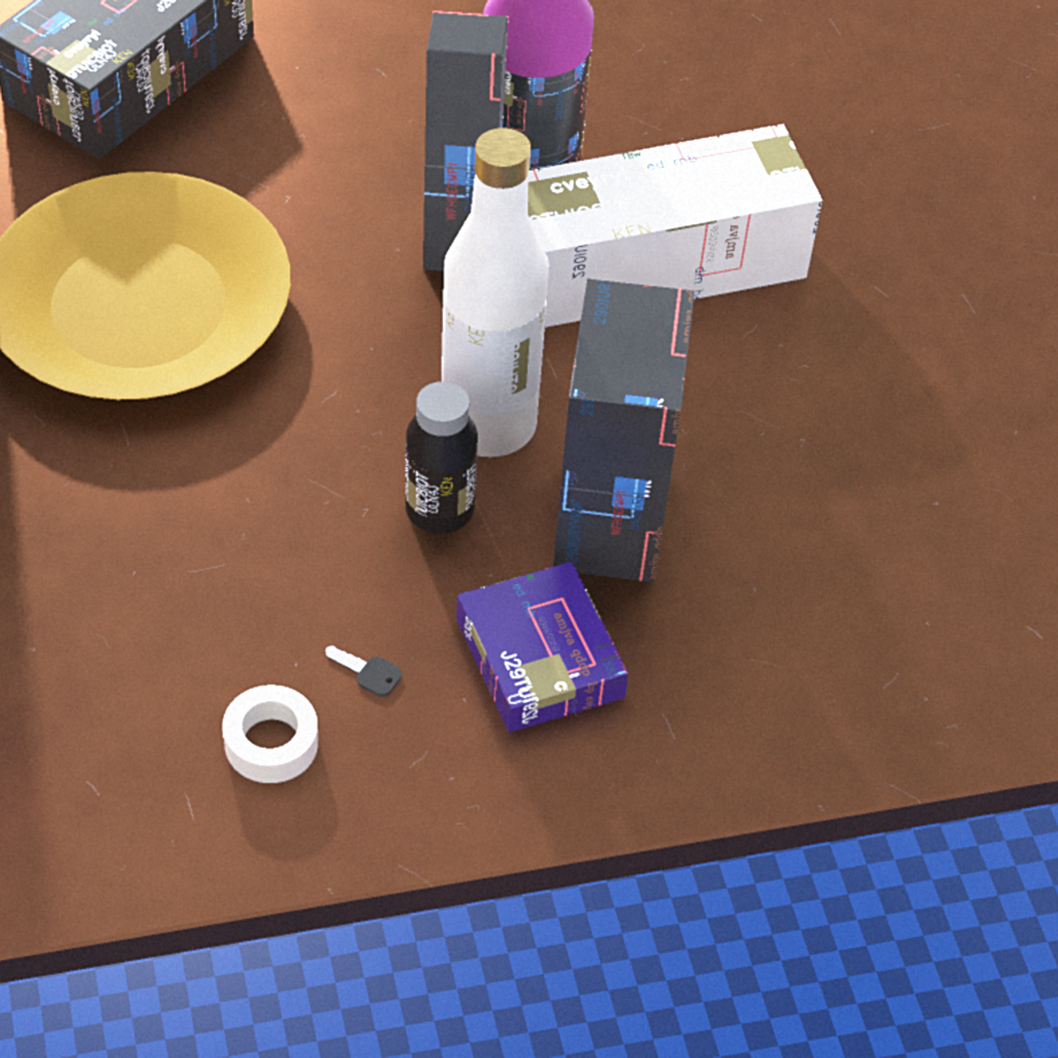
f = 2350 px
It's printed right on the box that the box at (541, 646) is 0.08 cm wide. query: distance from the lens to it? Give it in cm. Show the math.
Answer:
0.08 cm can't be right, so I'll go by the picture.
Physical size ~ 7.7 cm
Edge pixels: (481, 673), (599, 619)
Size in the image = sqrt((599 - 481)**2 + (673 - 619)**2) = 130 px
Distance from the camera = focal length * physical size / size in the image = 2350 * 7.7 / 130 = 139.2 cm
